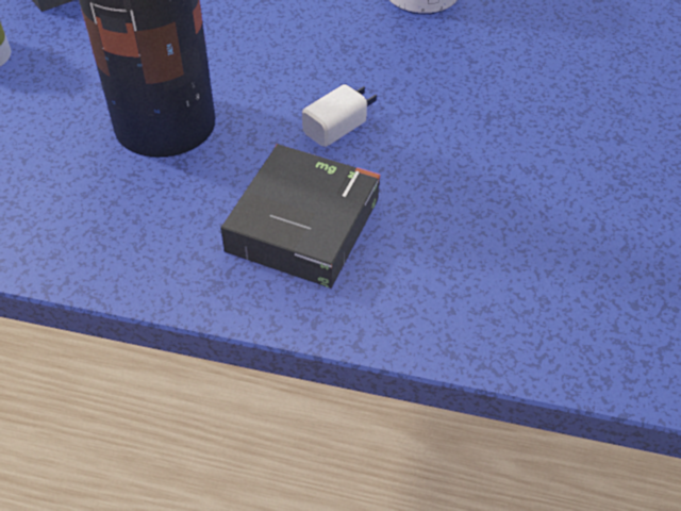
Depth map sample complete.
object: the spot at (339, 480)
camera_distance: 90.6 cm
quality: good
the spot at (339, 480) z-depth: 90.6 cm
